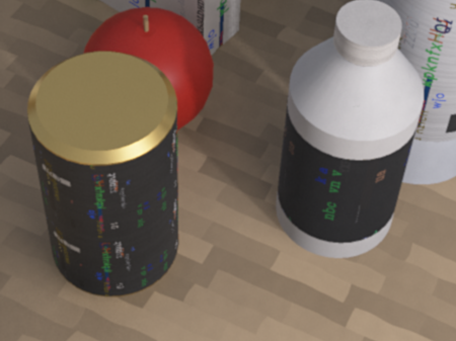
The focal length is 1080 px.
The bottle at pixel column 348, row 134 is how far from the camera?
0.505 meters
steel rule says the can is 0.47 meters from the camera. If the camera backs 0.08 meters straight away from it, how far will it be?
0.55 meters
